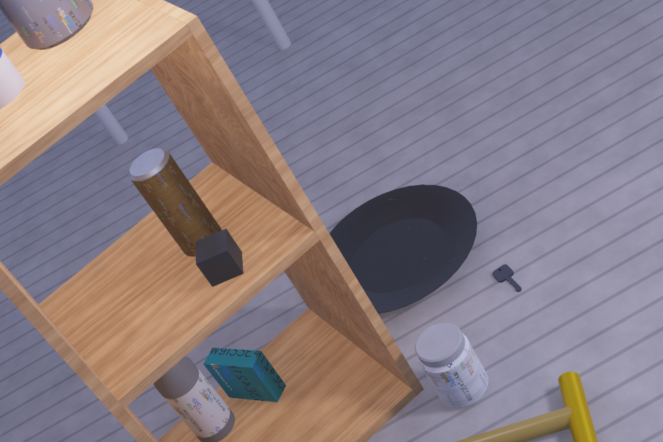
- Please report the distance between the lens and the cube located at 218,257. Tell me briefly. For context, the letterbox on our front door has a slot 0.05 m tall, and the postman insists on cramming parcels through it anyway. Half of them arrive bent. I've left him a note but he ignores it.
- Maybe 1.27 m.
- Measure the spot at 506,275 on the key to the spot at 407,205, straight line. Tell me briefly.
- About 0.25 m, straight-line.
